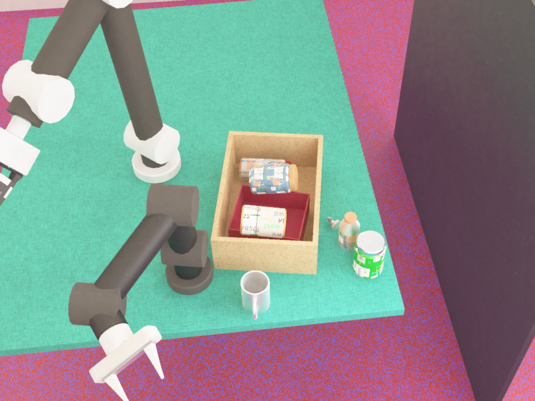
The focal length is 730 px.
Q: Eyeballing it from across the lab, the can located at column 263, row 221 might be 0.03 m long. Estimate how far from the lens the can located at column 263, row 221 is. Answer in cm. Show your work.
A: Real span ≈ 10.9 cm
Edge pixels: (241, 219), (285, 223)
Span in pixels = √((285 − 241)² + (223 − 219)²) = 44 px
Depth = focal length × real span ÷ span in pixels = 730 × 10.9 ÷ 44 = 180.8 cm
